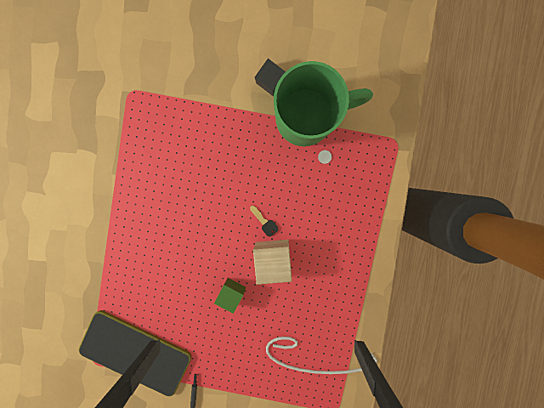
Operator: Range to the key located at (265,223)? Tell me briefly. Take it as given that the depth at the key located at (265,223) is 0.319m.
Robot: It's 0.319m, as stated.
